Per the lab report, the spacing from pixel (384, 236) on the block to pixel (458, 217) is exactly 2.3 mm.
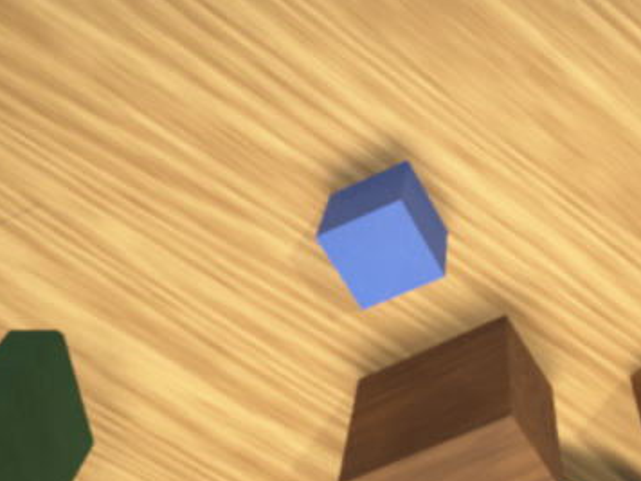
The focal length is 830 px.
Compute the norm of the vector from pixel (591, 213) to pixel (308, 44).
93 mm
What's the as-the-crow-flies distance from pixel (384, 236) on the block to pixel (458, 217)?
Roughly 33 mm. The 2.3 mm figure must have the wrong number or unit.
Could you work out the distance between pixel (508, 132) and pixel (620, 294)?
64 mm
